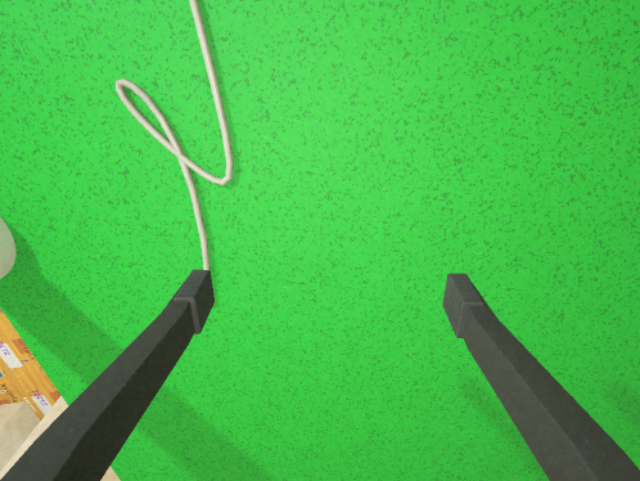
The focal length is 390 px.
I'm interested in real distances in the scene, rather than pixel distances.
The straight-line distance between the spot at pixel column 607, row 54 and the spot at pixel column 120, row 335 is 441 millimetres.
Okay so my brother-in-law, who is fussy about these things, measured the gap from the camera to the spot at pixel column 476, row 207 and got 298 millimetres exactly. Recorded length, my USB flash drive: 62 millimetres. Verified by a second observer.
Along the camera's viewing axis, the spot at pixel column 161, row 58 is 259 millimetres out.
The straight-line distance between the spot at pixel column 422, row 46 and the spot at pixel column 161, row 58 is 172 millimetres.
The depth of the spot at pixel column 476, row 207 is 298 millimetres.
